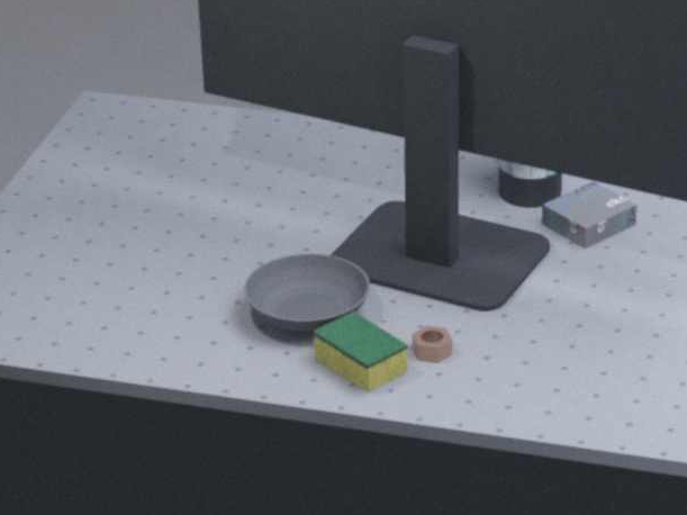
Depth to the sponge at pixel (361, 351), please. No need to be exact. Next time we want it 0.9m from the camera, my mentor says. About 2.4m
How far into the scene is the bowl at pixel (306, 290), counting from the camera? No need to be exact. About 2.6m
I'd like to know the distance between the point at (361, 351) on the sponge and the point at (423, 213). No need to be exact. About 0.2m
